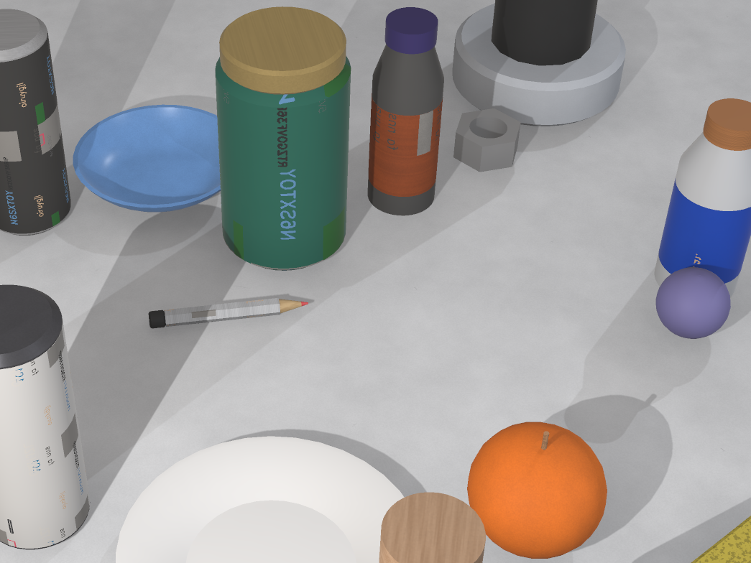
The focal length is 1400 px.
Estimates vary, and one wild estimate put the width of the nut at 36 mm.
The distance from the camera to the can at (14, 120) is 808 mm.
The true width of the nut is 40 mm.
